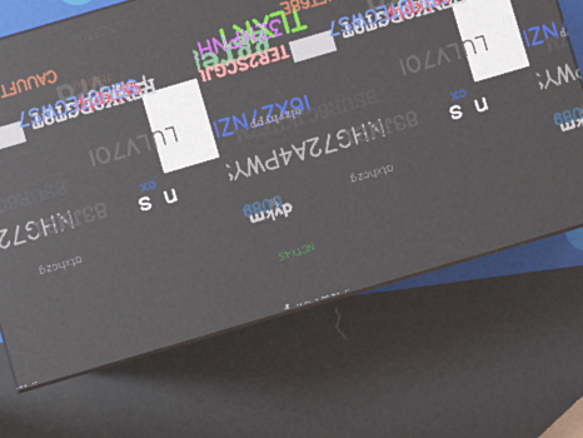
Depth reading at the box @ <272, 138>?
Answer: ~13.3 inches
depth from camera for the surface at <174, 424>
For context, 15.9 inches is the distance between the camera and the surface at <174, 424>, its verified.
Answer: 15.9 inches
